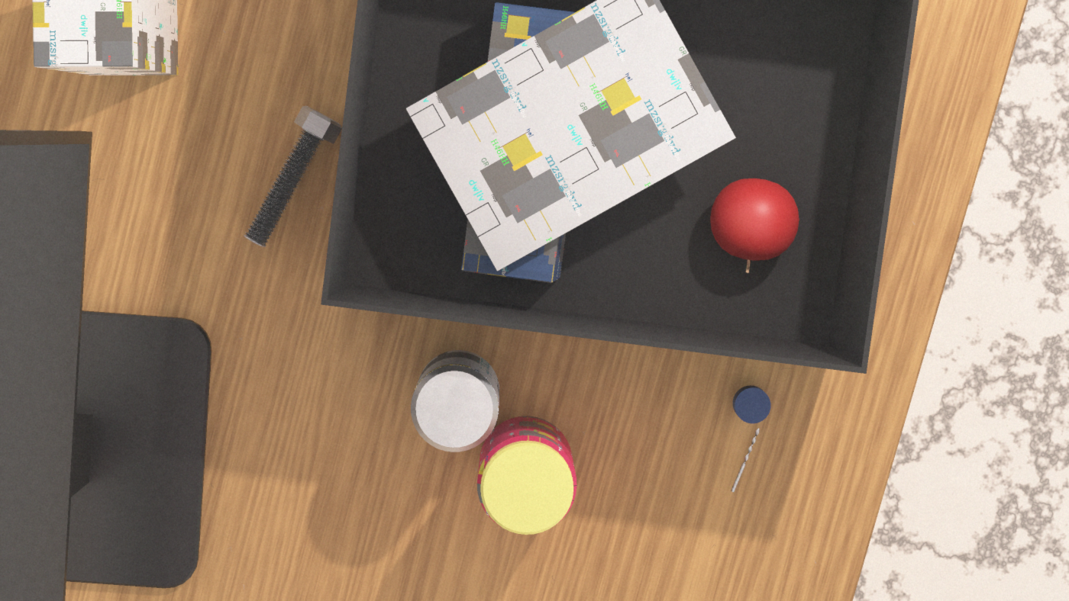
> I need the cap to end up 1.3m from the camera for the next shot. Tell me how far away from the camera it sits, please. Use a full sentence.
The camera depth at the cap is 1.7m.
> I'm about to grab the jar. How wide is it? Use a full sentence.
Edge to edge, the jar spans 0.07m.
